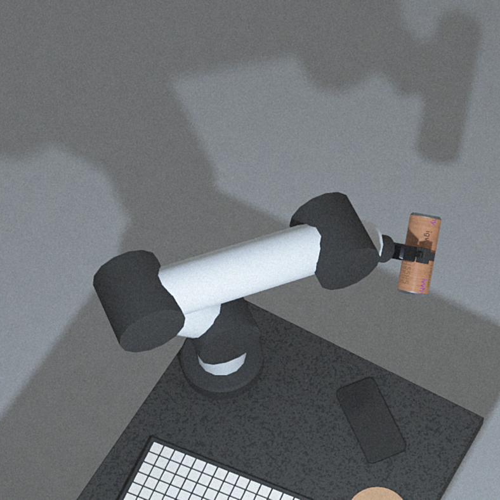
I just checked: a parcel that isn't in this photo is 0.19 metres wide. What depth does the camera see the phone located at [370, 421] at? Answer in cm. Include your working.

Physical size ≈ 6.7 cm
Endpoints: (352, 429), (389, 411)
Size in the image = √((389 − 352)² + (429 − 411)²) = 41 px
Focal length ≈ 1600 px
Depth = focal length × physical size / size in the image = 1600 × 6.7 / 41 = 261.5 cm
